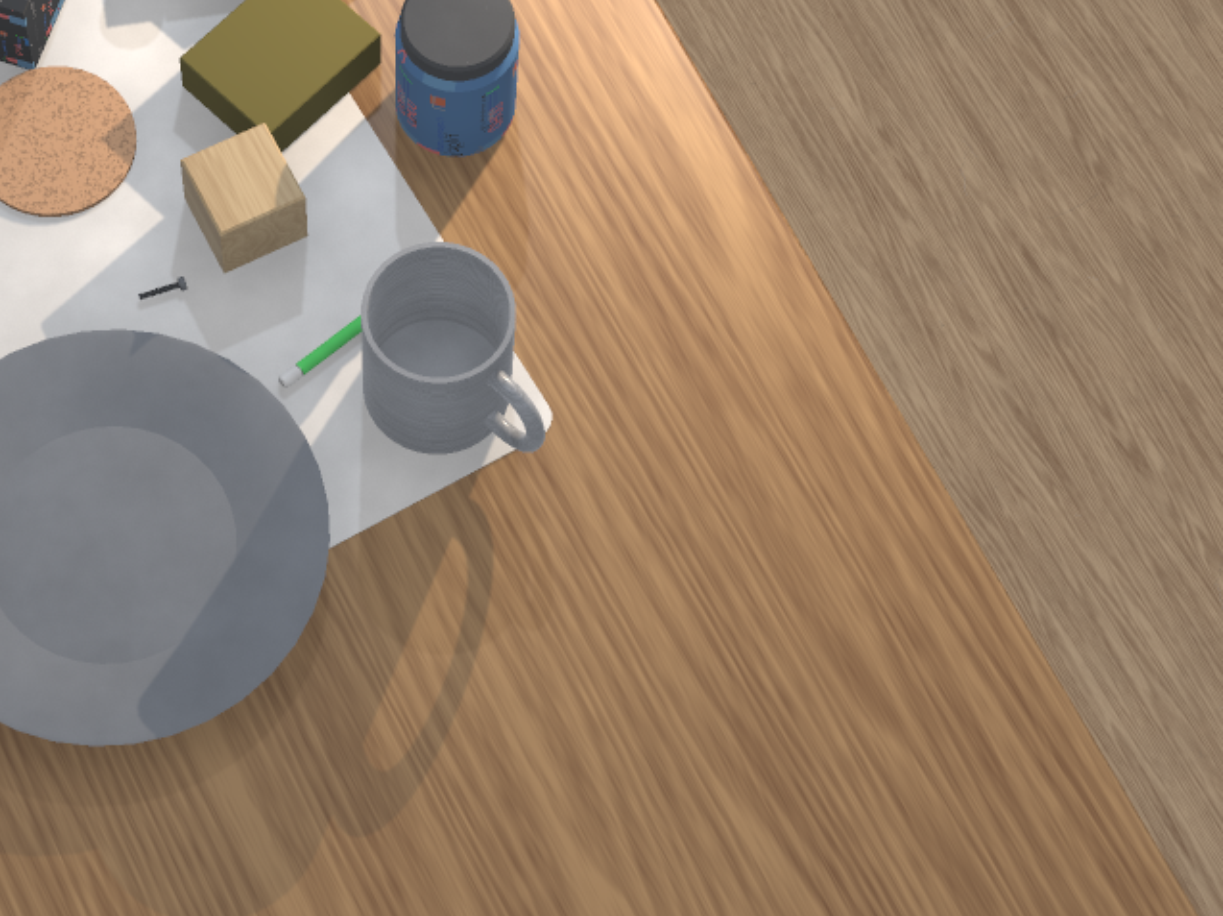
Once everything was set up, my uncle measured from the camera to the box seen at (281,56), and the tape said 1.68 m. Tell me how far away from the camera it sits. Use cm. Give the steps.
Depth ≈ 168.0 cm (given)
There's nothing to calculate: the depth is 168.0 cm.
